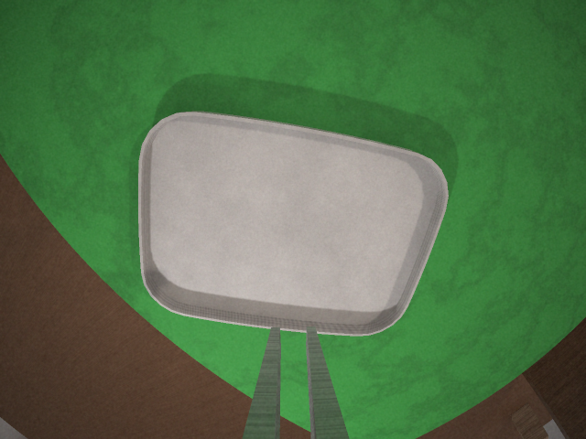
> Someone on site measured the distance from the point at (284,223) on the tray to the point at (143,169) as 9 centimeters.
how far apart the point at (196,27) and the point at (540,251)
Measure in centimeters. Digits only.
32
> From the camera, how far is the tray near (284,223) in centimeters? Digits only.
18
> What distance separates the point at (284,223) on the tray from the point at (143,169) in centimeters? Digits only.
9
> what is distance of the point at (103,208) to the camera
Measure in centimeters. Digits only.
18
